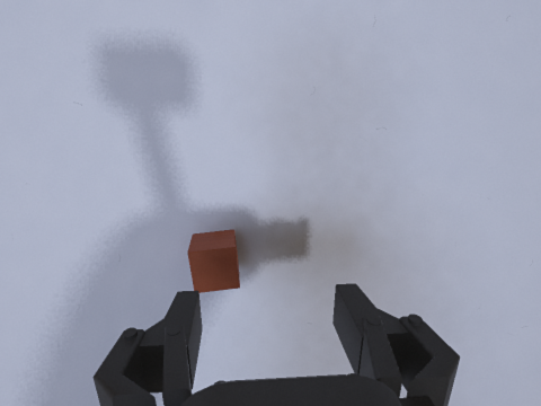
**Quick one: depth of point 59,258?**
around 0.206 m

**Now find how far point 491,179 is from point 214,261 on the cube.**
around 0.208 m

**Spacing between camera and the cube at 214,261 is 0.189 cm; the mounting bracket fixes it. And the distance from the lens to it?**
0.189 cm can't be right. It looks like about 0.189 m.

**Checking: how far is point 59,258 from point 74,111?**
around 0.104 m

